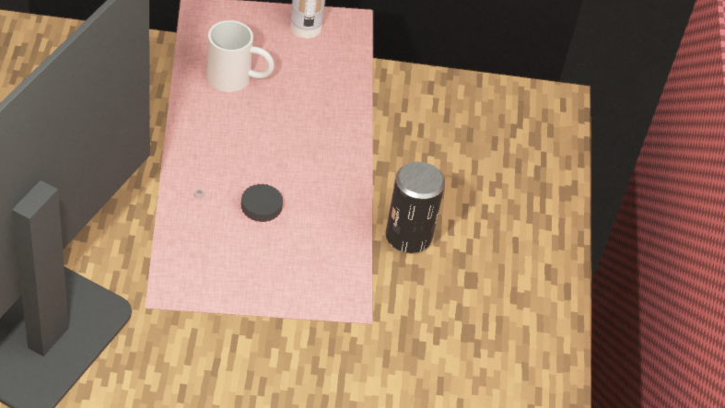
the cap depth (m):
2.11
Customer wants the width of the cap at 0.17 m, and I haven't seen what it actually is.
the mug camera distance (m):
2.21
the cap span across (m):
0.06
